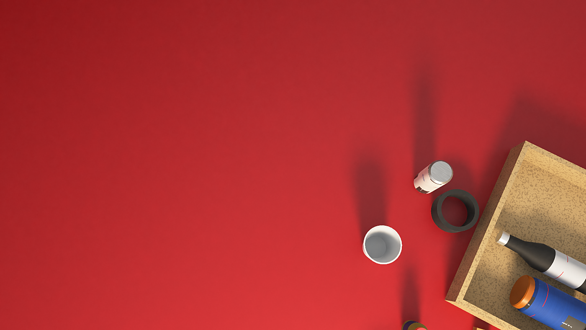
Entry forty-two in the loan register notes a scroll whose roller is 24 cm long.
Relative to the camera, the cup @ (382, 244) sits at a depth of 111.1 cm.
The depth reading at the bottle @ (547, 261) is 104.7 cm.
